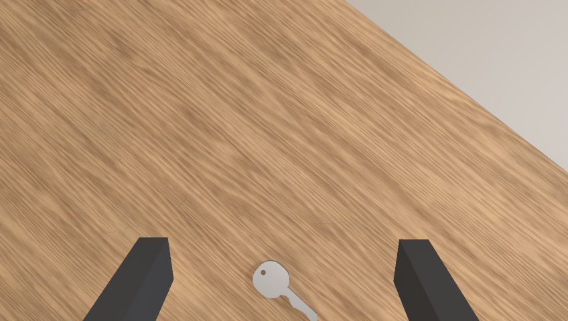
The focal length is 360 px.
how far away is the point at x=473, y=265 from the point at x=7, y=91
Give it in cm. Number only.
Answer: 41.4
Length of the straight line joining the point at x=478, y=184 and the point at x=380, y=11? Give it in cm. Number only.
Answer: 80.5
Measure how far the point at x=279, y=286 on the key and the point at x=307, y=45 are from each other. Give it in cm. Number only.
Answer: 19.4
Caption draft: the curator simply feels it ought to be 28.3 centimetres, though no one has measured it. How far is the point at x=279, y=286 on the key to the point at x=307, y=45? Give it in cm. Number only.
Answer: 19.4
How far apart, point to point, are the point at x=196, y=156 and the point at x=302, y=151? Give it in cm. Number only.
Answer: 8.8
